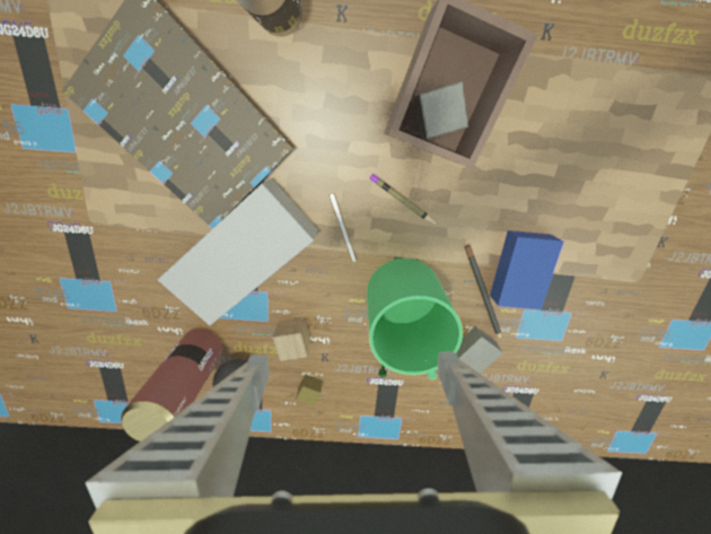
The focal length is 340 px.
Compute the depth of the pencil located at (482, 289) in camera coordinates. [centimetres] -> about 41.1cm
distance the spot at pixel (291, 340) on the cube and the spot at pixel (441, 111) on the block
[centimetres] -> about 29.1cm
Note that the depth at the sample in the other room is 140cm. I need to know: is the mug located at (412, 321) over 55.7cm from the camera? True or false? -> false
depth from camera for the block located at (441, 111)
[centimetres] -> about 30.7cm
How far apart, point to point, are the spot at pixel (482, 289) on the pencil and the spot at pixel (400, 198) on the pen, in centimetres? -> about 15.1cm
